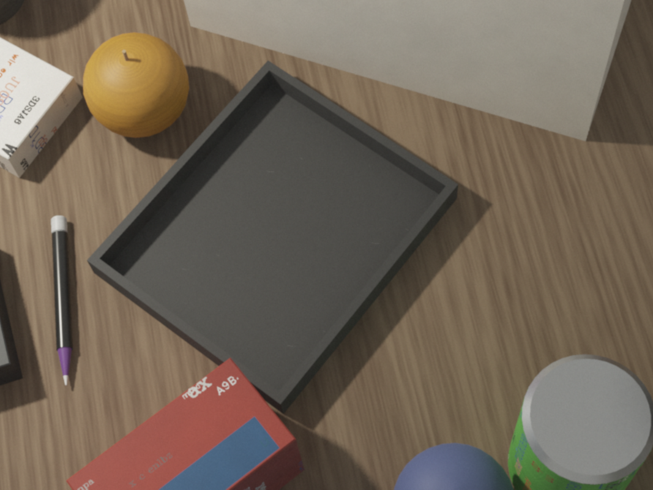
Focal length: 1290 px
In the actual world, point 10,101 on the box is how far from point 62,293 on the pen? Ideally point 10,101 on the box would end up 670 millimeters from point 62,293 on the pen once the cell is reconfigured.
144 millimeters
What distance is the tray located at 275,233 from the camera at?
878 millimeters
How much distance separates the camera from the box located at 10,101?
900 millimeters
